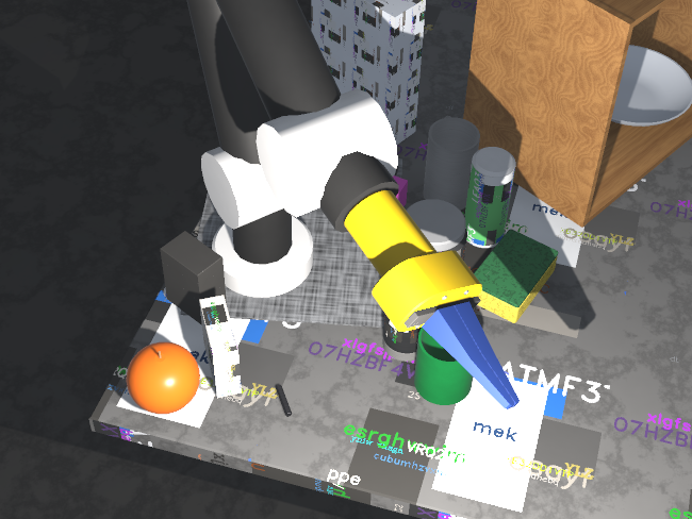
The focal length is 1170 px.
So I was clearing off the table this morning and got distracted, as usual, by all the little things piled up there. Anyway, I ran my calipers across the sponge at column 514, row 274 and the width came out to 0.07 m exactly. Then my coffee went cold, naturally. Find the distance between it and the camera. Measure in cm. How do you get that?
Real size = 7.0 cm, as given
Opposite edges: (487, 256), (536, 292)
Size in the image = √((536 - 487)² + (292 - 256)²) = 61 px
Distance from the camera = focal length × real size / size in the image = 1170 × 7.0 / 61 = 134.3 cm
